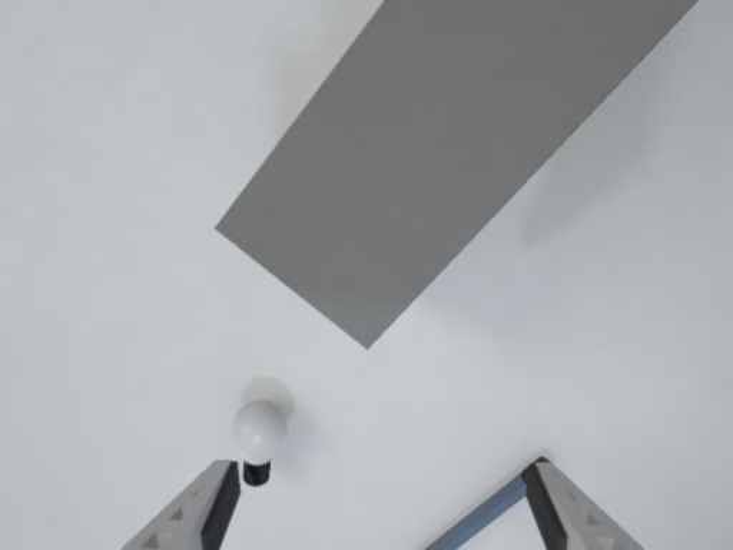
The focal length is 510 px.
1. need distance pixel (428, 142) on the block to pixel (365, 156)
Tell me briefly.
Approximately 16 mm.
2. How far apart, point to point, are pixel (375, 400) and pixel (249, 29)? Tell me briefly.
I'd say 155 mm.
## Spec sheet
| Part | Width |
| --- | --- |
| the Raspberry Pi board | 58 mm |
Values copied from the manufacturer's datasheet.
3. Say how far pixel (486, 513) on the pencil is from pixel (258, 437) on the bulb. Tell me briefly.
Around 107 mm.
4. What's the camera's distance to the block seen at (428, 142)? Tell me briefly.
127 mm, roughly.
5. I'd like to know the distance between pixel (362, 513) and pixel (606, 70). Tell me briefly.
About 211 mm apart.
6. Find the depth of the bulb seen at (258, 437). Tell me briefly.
The depth is 207 mm.
